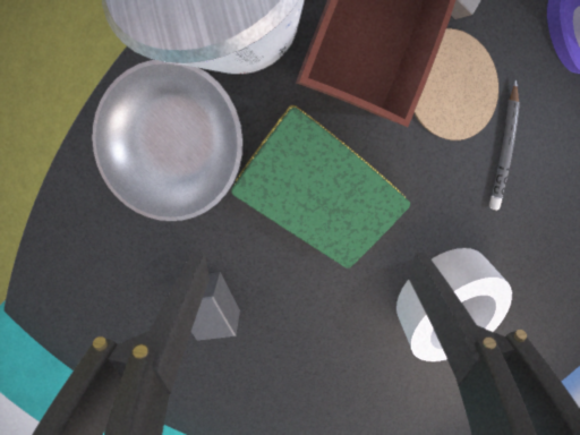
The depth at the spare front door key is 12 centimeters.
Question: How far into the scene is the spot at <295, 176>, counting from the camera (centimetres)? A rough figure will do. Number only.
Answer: 18

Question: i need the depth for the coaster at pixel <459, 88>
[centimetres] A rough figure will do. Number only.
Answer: 17

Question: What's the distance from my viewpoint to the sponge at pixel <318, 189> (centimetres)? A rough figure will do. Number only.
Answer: 18

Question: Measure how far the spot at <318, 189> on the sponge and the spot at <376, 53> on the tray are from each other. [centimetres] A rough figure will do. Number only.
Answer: 10

